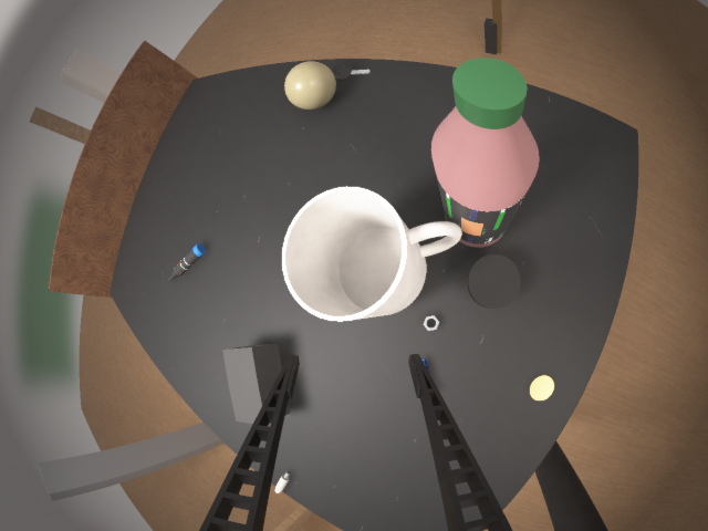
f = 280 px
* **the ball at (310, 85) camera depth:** 10.9 inches
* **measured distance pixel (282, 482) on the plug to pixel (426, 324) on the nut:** 10.8 inches
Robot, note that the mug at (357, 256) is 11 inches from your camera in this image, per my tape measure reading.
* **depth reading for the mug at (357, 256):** 11 inches
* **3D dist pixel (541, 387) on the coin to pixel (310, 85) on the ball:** 15.8 inches
